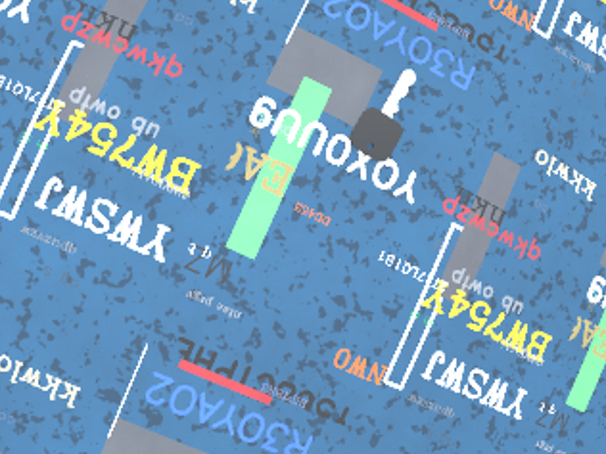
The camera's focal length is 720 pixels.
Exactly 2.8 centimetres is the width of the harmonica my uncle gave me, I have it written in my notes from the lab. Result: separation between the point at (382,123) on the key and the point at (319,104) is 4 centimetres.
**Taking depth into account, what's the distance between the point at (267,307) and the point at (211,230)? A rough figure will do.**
6 centimetres

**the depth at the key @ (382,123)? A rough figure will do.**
44 centimetres

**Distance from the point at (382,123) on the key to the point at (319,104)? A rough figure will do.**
4 centimetres

